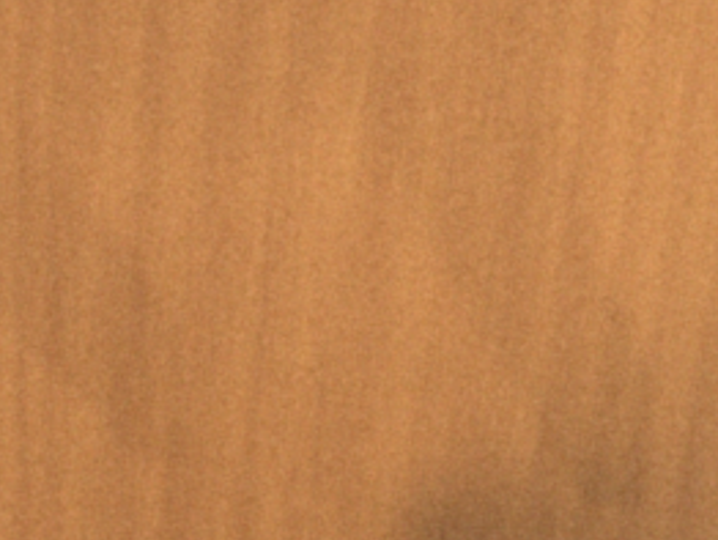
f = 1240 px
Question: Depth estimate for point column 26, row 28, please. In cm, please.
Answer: 11.3 centimeters

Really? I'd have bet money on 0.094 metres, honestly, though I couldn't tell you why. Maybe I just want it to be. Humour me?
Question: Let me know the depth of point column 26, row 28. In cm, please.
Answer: 11.3 centimeters

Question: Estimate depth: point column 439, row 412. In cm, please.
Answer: 11.5 centimeters

